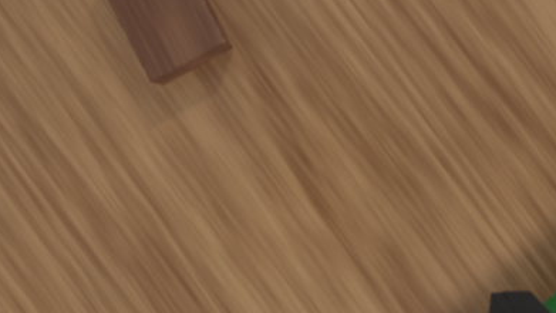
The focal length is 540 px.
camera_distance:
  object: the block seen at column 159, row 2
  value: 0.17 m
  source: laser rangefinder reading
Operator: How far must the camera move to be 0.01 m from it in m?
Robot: 0.16
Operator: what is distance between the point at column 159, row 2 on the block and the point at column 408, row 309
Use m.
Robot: 0.129
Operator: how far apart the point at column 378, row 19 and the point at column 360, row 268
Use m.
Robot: 0.084
